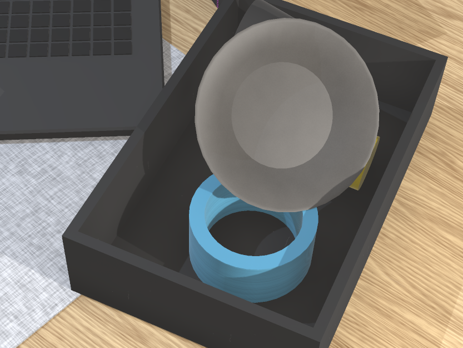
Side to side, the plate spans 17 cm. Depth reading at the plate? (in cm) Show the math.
Real size = 17.0 cm (your figure)
Opposite edges: (195, 114), (378, 114)
Size in the image = 378 − 195 = 183 px
Focal length ≈ 1000 px
Depth = focal length × real size / size in the image = 1000 × 17.0 / 183 = 92.9 cm
